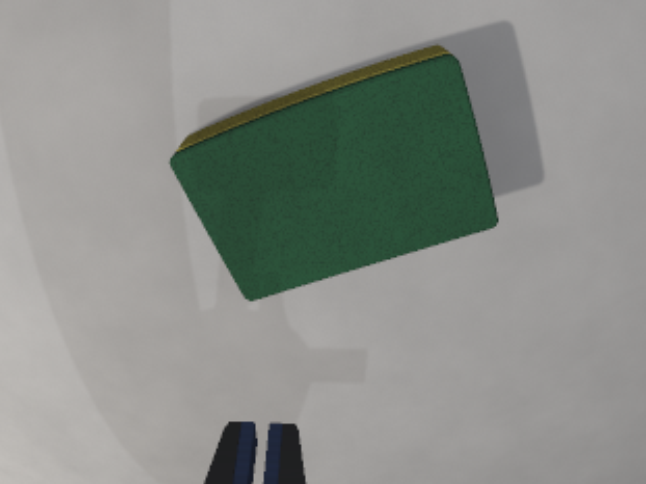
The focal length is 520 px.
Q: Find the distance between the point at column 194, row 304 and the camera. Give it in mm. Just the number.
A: 253
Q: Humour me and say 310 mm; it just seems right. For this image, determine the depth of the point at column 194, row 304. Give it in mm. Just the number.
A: 253
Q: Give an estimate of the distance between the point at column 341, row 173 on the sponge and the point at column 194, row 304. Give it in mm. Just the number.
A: 111
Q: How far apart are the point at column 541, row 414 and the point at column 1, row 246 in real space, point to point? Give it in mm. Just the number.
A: 332
